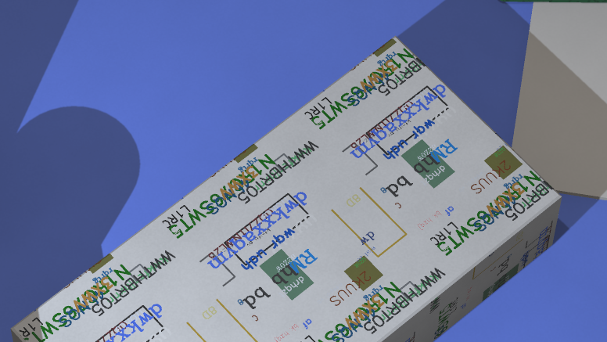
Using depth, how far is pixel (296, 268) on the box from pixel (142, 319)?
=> ~0.054 meters
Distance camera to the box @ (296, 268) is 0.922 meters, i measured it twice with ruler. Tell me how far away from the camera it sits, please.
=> 0.922 meters
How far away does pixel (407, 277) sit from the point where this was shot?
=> ~0.921 meters
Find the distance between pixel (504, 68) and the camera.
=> ~1.004 meters
